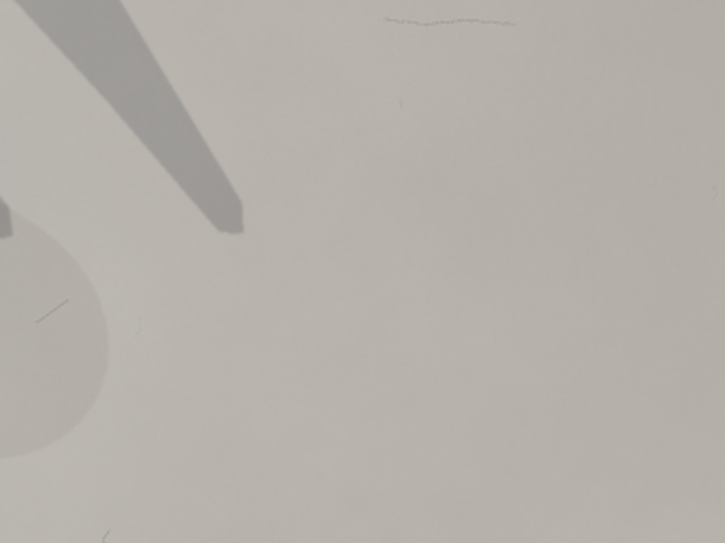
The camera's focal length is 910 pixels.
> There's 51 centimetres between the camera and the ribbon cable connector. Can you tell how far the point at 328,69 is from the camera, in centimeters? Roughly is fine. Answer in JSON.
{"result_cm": 15}
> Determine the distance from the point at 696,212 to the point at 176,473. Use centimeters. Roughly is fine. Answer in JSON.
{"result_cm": 11}
